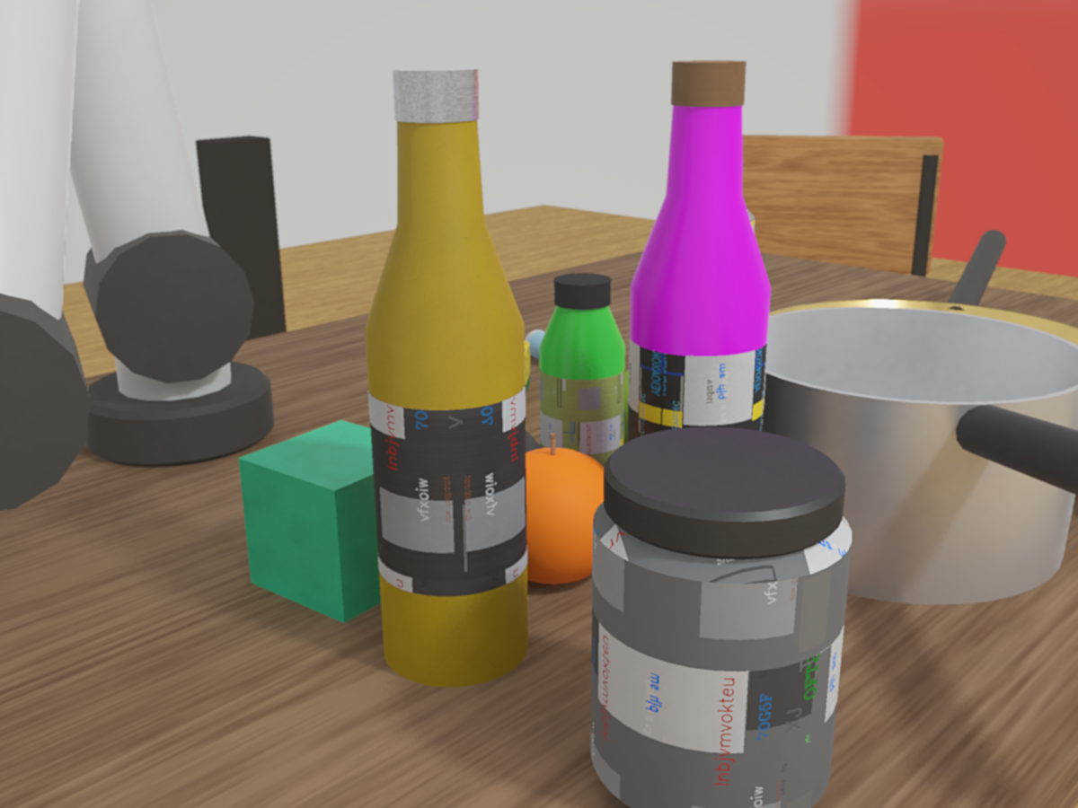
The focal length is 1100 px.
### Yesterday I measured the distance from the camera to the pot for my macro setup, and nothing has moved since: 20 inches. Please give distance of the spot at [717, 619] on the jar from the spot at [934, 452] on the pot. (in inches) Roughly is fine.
8

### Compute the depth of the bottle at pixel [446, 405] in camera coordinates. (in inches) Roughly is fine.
17

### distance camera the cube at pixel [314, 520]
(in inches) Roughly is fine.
20

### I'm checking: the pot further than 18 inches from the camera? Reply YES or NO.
YES.

